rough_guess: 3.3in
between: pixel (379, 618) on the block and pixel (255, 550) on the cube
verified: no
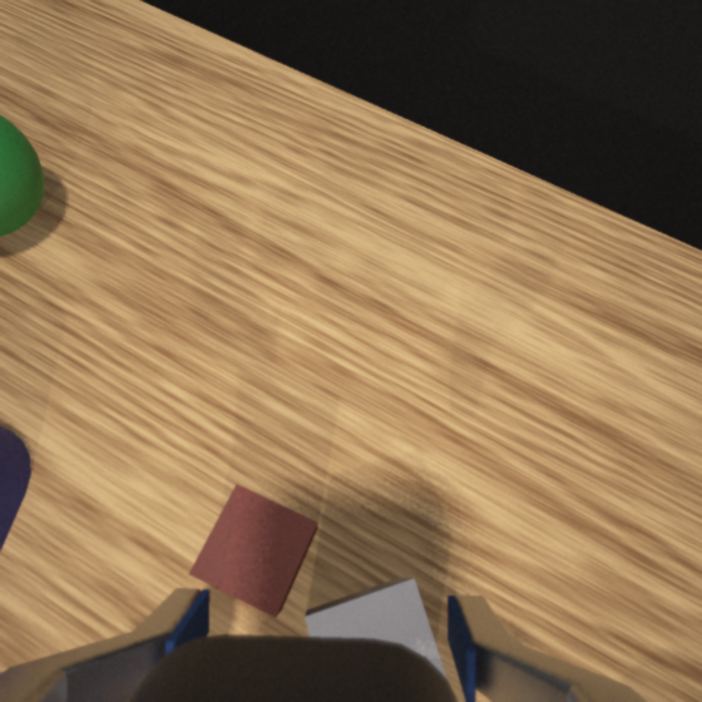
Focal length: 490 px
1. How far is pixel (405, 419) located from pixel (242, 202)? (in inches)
Approximately 5.4in.
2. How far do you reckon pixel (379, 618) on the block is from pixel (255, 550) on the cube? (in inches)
Estimated: 1.7in.
